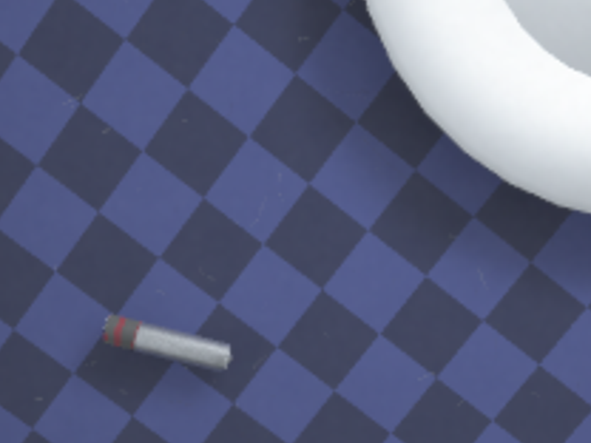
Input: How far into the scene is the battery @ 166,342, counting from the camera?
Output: about 0.236 m
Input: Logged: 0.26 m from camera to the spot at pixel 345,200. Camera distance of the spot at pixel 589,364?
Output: about 0.261 m
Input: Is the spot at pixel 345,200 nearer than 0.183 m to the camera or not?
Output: nope
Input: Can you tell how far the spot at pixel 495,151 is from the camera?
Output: about 0.245 m
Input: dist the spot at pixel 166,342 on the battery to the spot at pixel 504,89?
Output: about 0.149 m
